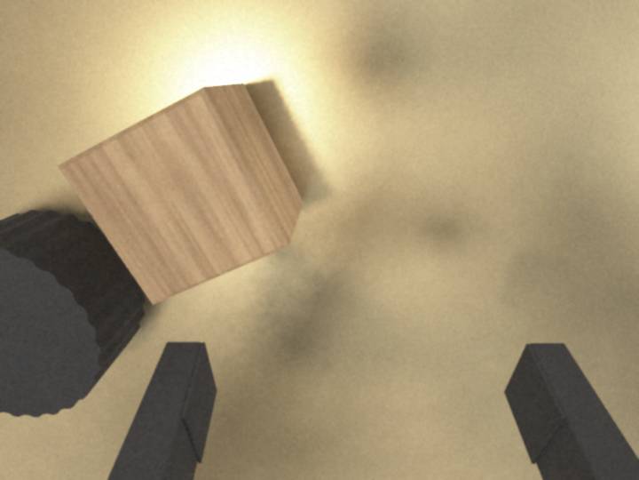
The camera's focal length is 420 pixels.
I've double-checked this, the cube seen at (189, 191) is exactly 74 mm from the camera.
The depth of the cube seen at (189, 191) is 74 mm.
